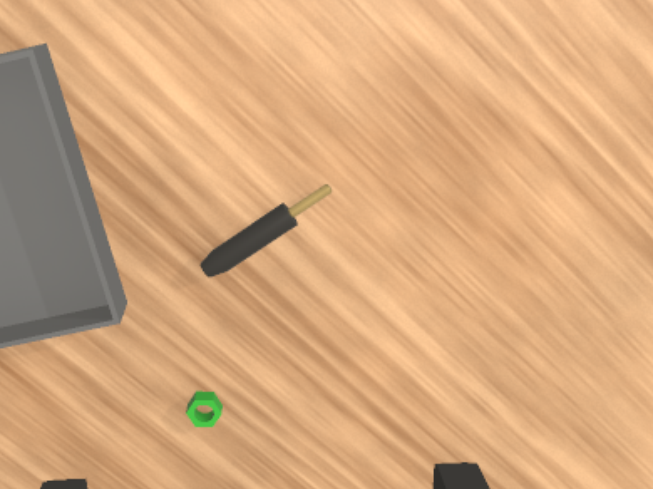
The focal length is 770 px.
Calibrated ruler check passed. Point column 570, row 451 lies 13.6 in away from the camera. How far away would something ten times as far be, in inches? 136 in
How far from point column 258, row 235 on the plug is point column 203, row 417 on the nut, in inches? about 3.4 in
